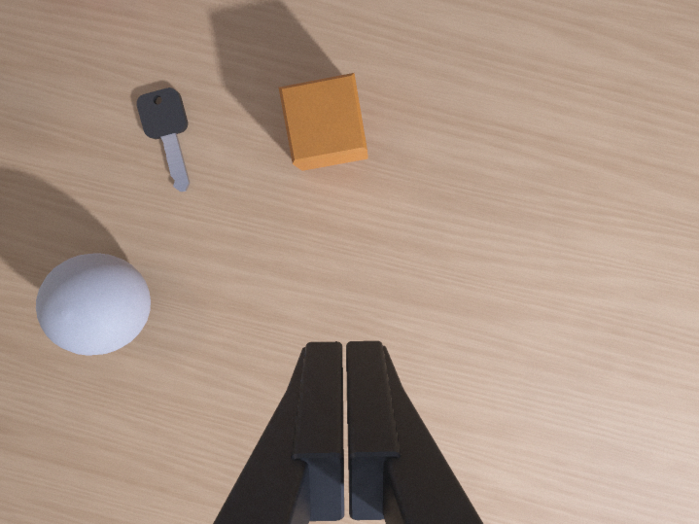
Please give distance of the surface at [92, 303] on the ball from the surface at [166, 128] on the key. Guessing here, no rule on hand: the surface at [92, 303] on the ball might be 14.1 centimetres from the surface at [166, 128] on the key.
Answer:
8.3 centimetres
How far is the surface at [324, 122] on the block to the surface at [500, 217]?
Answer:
8.9 centimetres
